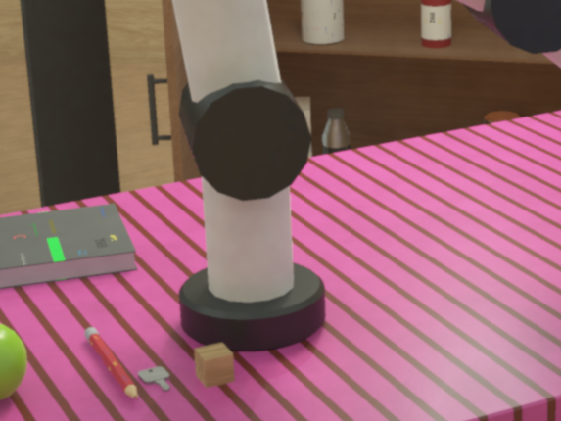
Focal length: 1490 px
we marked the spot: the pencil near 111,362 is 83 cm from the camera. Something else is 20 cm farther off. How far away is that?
It works out to 103 cm.
